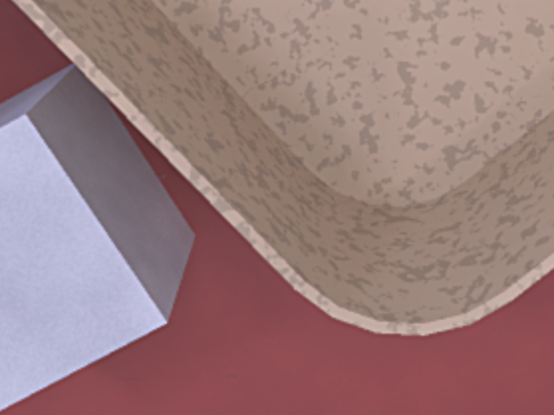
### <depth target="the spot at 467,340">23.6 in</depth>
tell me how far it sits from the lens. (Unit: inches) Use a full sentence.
Measured from the camera, the spot at 467,340 is 23.6 in away.

